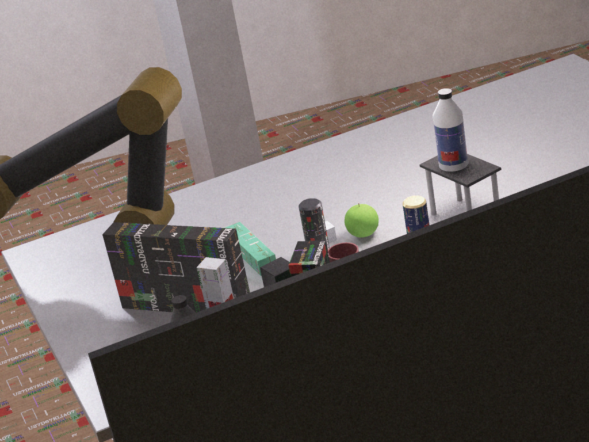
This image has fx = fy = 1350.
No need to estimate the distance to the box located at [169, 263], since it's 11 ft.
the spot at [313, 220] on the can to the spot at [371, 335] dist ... 2.5 ft
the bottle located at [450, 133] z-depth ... 11.4 ft
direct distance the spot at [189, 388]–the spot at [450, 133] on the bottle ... 3.8 ft
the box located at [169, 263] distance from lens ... 11 ft
